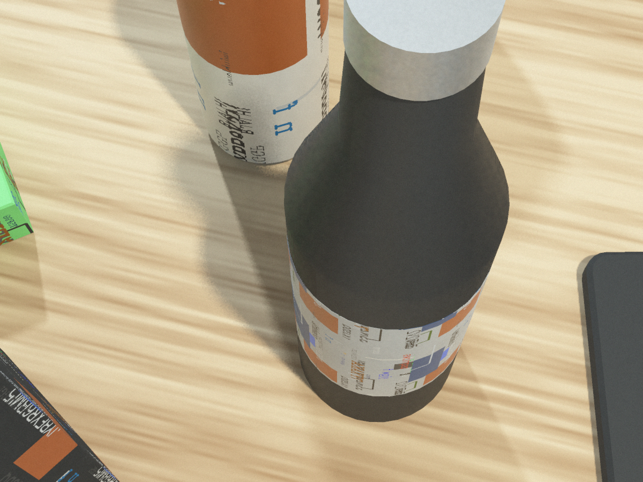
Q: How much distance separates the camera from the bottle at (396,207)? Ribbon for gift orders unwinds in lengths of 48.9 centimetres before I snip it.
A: Roughly 24.3 centimetres from the viewpoint.
